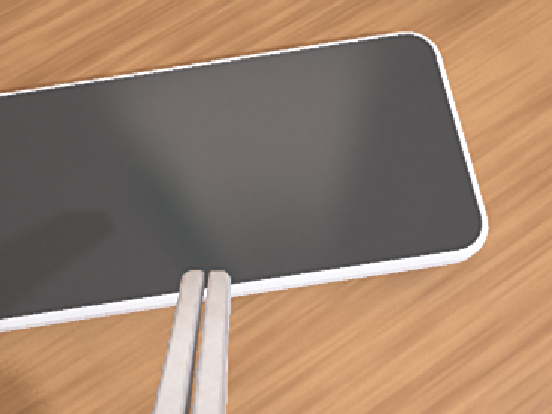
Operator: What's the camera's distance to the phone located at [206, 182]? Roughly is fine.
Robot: Approximately 16 centimeters.
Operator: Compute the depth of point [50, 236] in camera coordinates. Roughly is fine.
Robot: Approximately 16 centimeters.
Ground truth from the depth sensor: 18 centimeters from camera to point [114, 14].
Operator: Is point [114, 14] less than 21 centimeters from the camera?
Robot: Yes.
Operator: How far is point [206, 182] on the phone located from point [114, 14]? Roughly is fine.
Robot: Approximately 7 centimeters.
